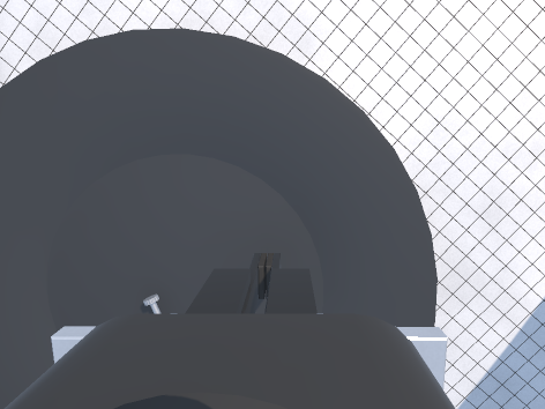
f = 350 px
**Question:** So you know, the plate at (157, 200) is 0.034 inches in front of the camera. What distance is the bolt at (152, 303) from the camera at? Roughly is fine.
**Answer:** ~7 inches.

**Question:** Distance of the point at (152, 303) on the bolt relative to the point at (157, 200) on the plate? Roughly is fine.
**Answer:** ~2 inches.

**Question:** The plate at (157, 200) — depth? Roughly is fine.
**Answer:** That 0.034 inches doesn't fit this picture. I'd estimate 7 inches.

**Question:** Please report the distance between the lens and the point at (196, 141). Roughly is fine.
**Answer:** ~7 inches.

